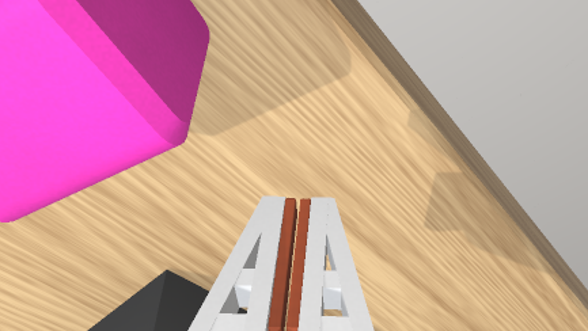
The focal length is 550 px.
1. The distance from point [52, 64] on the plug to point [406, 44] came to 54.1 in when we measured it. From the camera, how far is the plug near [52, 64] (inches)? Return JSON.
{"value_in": 4.1}
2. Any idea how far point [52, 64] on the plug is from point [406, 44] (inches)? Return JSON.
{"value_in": 54.1}
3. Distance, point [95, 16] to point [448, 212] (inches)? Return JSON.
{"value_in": 5.8}
